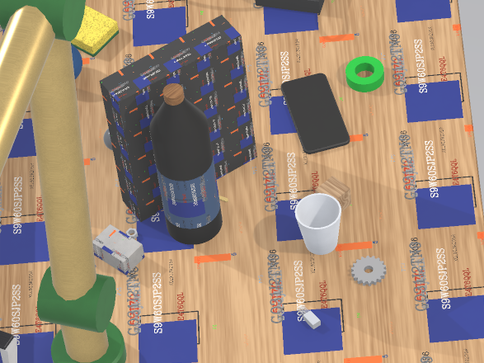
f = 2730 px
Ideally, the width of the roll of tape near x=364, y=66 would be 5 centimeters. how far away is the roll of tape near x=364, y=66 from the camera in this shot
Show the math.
Actual size: about 6.1 cm
Edges: (345, 74), (383, 74)
Size in pixels = 383 - 345 = 38 px
Depth = focal length * actual size / size in pixels = 2730 * 6.1 / 38 = 438.2 cm
